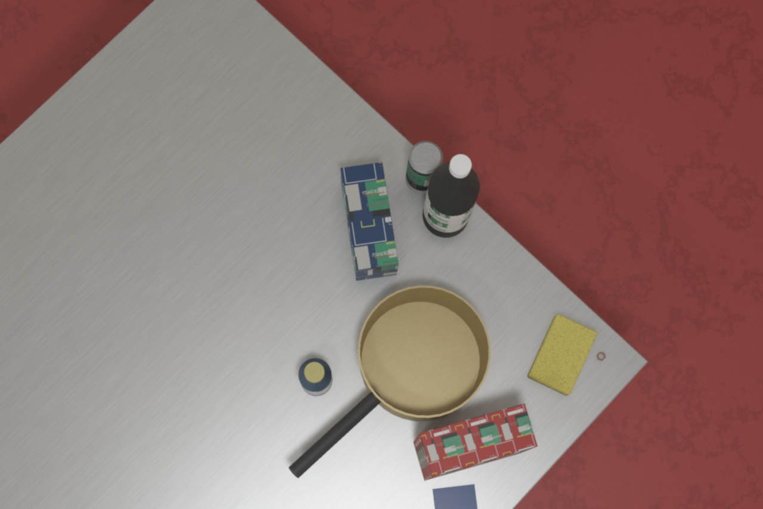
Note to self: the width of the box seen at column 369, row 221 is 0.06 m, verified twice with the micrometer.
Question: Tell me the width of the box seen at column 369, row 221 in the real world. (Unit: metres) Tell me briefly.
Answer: 0.06 m, as you mentioned.

